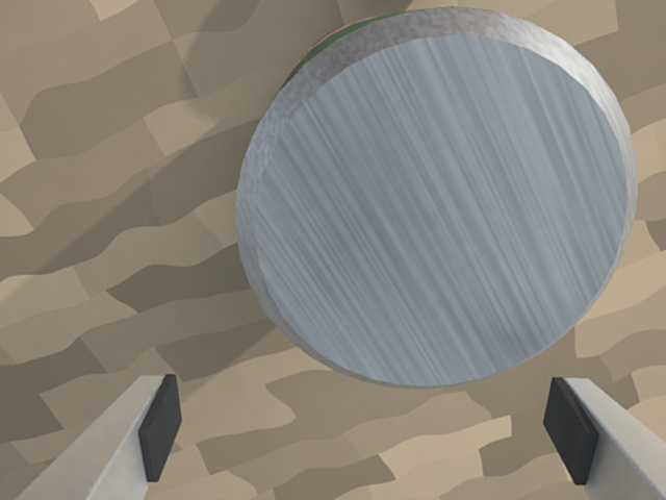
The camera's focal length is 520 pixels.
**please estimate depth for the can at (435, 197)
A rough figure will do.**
Measured from the camera, the can at (435, 197) is 9cm away.

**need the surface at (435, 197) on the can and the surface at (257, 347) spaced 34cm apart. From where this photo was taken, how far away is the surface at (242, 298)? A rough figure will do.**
The surface at (242, 298) is at a depth of 22cm.

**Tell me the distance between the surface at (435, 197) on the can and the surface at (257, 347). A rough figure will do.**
The straight-line distance between the surface at (435, 197) on the can and the surface at (257, 347) is 16cm.

